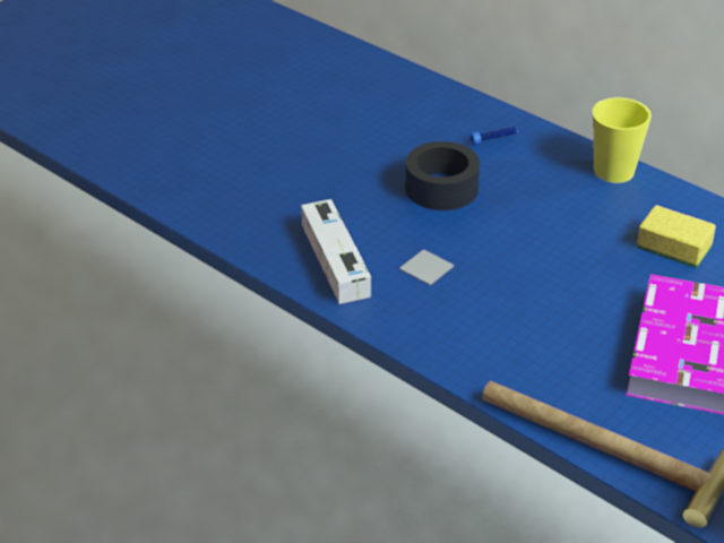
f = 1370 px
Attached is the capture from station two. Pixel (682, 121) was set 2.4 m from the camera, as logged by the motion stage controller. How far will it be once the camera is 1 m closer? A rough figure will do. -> 1.4 m.
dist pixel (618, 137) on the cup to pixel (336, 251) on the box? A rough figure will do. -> 0.5 m.
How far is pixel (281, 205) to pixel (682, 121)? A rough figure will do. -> 0.8 m.
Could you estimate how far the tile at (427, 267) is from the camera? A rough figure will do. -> 1.9 m.
